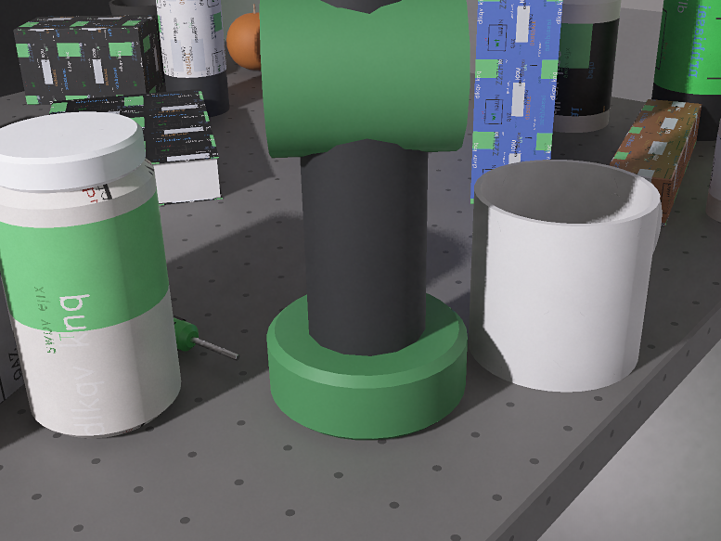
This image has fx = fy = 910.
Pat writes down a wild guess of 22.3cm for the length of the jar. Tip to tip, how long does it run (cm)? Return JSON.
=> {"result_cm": 14.7}
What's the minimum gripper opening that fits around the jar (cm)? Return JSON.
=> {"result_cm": 6.9}
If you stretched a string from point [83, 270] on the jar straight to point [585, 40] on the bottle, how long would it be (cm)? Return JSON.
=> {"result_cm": 53.3}
